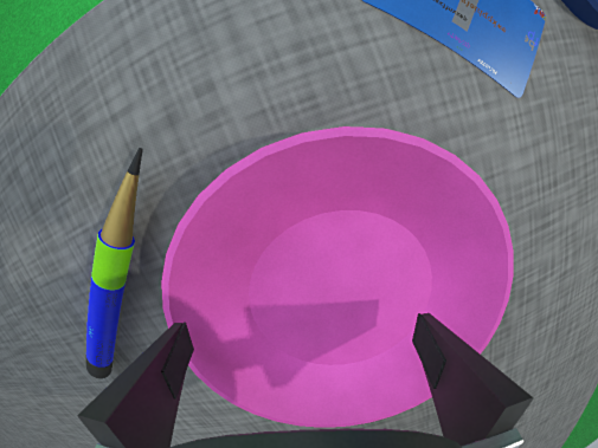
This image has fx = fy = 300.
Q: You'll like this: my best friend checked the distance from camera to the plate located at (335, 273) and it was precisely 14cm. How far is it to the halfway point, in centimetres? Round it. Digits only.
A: 7
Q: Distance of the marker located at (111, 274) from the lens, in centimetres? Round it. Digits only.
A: 13
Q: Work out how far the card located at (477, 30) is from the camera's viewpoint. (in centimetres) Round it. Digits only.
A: 10
